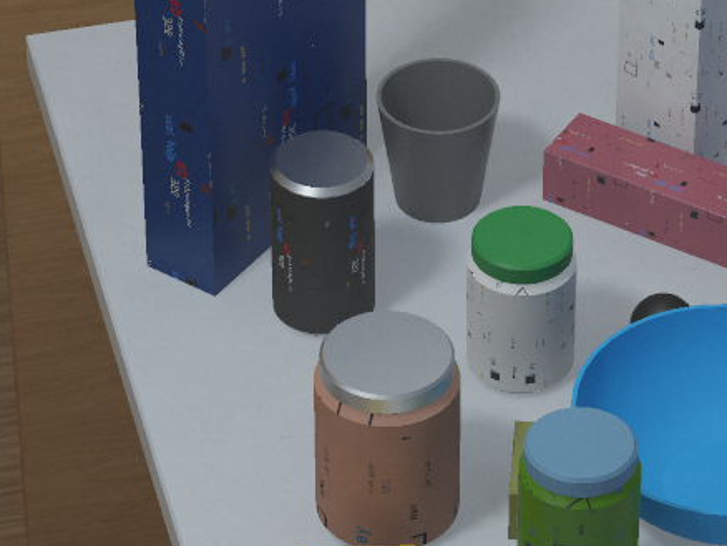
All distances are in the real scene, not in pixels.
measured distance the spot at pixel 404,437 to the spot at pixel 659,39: 40 cm
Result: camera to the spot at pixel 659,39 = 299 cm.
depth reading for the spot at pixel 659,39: 299 cm
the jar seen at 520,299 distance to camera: 285 cm
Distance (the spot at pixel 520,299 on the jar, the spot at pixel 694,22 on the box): 24 cm
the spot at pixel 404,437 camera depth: 273 cm
